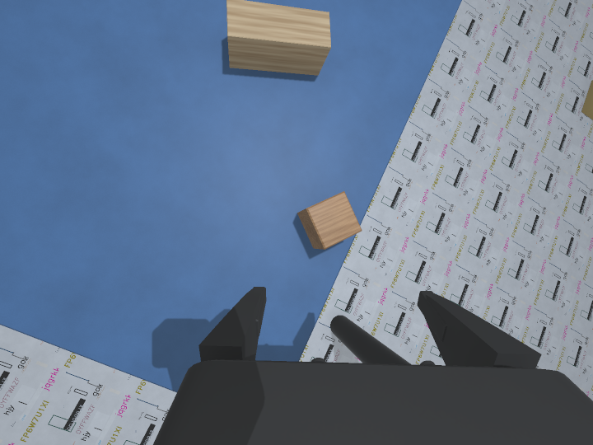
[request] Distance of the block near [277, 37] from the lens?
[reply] 26 cm
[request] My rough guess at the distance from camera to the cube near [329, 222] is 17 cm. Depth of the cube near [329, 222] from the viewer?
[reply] 26 cm
